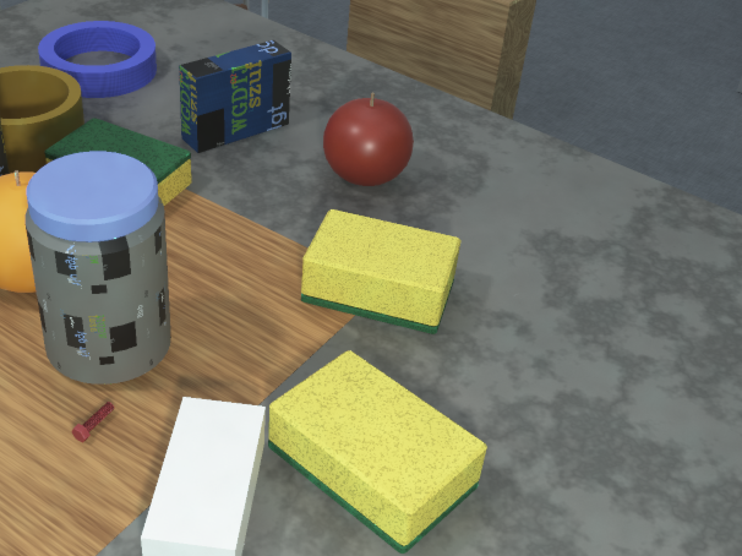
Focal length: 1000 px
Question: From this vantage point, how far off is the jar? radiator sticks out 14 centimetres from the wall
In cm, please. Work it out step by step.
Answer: True size ≈ 13.6 cm
Edges: (84, 152), (121, 381)
Apparent size = √((121 - 84)² + (381 - 152)²) = 232 px
Distance = focal length × true size / apparent size = 1000 × 13.6 / 232 = 58.6 cm
